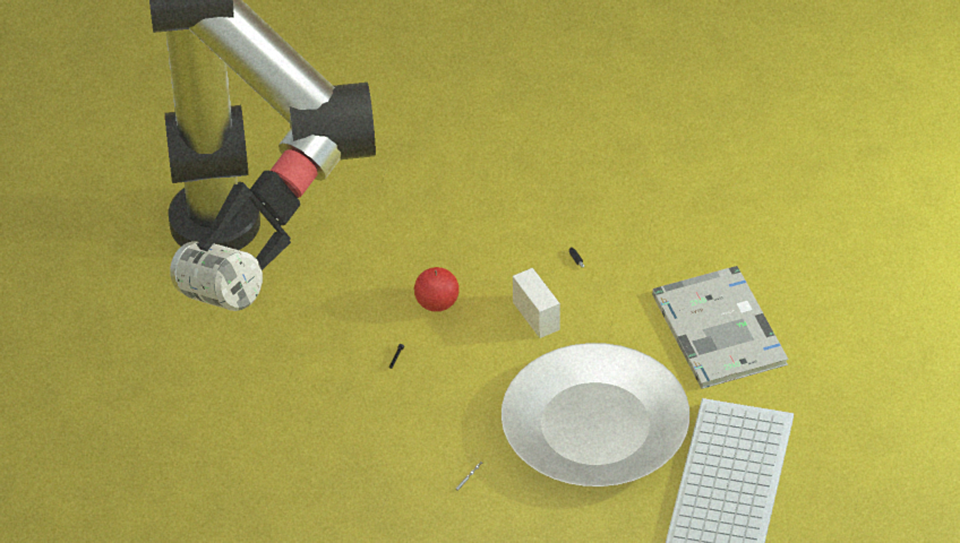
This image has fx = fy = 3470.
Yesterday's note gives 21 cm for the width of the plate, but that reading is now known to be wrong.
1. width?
26 cm.
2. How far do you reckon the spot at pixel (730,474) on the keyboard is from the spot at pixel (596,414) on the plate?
22 cm.
